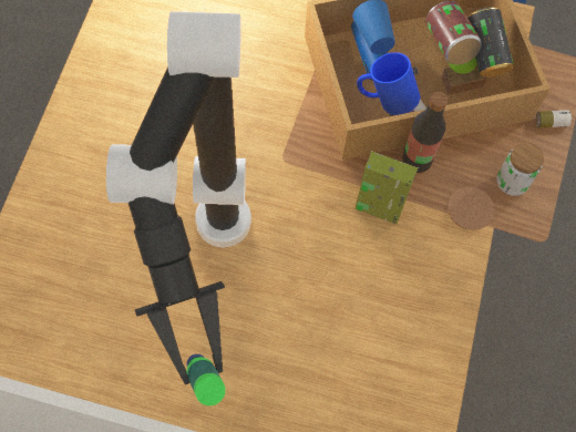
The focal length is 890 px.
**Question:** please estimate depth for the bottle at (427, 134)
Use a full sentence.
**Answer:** Relative to the camera, the bottle at (427, 134) sits at a depth of 161.4 cm.

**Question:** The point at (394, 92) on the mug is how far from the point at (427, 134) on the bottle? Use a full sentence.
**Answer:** Going straight from the point at (427, 134) on the bottle to the point at (394, 92) on the mug covers 12.2 cm.

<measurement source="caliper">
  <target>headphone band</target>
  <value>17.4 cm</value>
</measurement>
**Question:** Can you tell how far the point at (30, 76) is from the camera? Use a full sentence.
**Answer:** The point at (30, 76) has a depth from the camera of 275.8 cm.

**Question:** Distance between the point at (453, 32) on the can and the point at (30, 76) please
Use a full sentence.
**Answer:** Taking depth into account, the point at (453, 32) on the can and the point at (30, 76) are 155.6 cm apart.

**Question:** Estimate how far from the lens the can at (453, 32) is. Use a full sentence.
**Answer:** Along the camera's viewing axis, the can at (453, 32) is 168.3 cm out.

